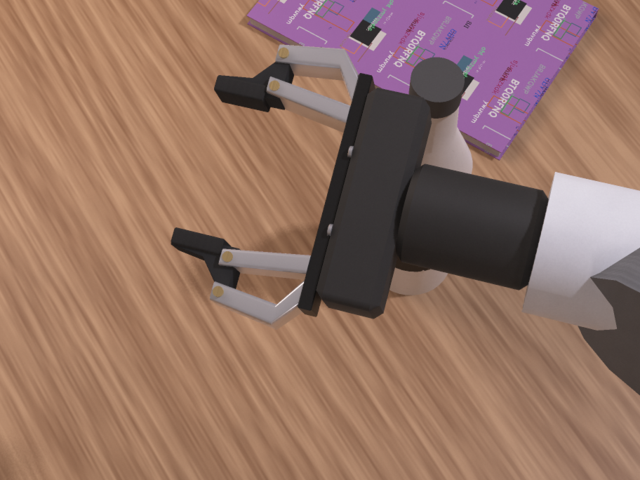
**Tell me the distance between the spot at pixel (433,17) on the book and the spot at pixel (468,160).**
About 247 millimetres apart.

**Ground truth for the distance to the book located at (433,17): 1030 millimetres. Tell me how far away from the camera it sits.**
It's 1030 millimetres away.

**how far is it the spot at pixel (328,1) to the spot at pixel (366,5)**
Straight line: 32 millimetres.

